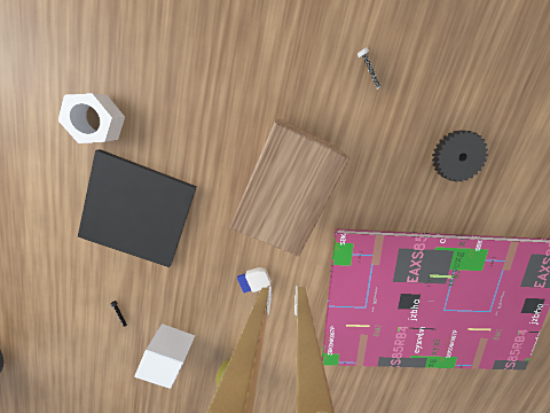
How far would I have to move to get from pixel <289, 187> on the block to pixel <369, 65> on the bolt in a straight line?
approx. 13.2 cm
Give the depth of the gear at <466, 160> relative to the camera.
approx. 25.4 cm
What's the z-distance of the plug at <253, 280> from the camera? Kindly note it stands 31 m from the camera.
31 m can't be right. It looks like about 30.8 cm.
